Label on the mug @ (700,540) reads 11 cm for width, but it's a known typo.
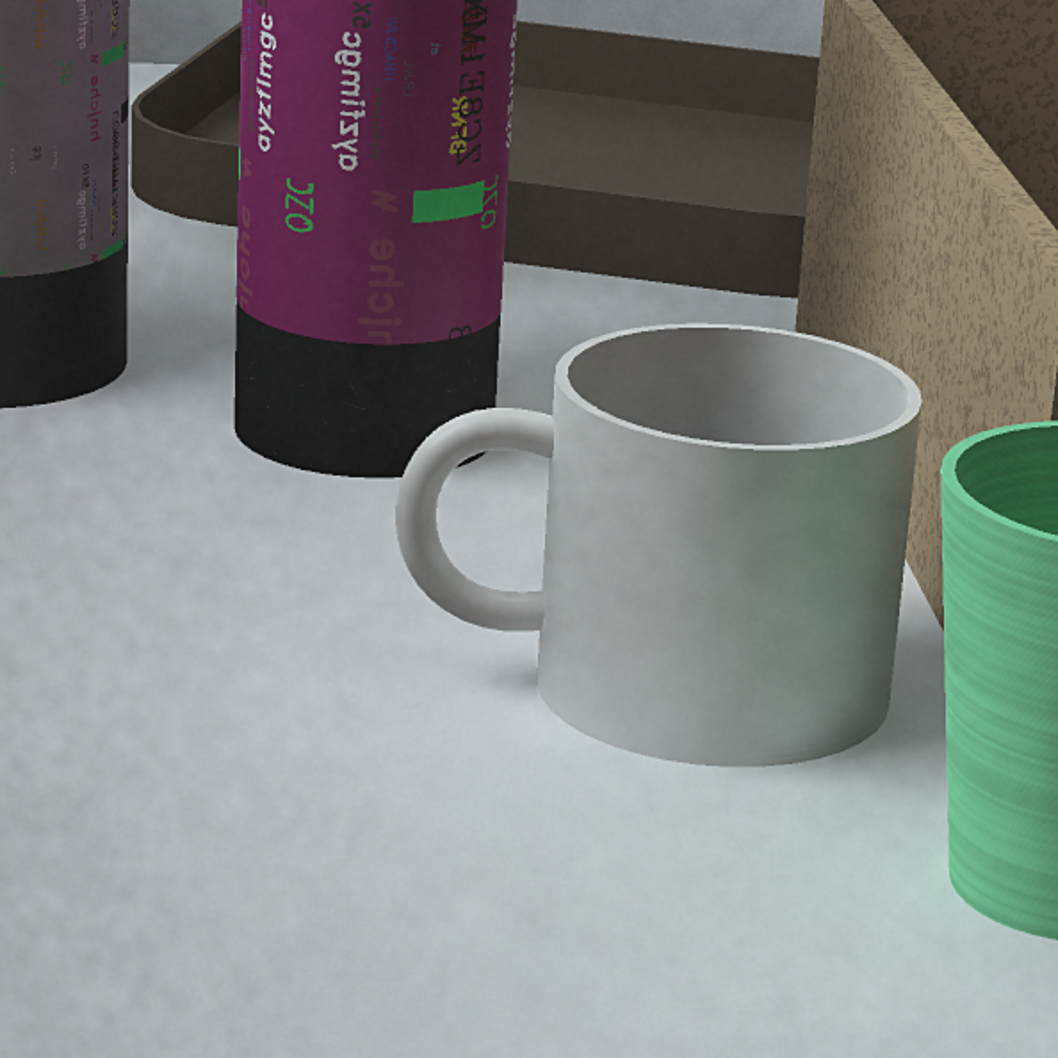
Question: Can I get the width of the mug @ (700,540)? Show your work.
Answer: Distance ≈ 83.3 cm
Opposite edges: (395, 510), (903, 564)
Size in pixels = √((903 - 395)² + (564 - 510)²) = 511 px
Focal length ≈ 3460 px
Real size = distance × size in pixels / focal length = 83.3 × 511 / 3460 = 12.3 cm
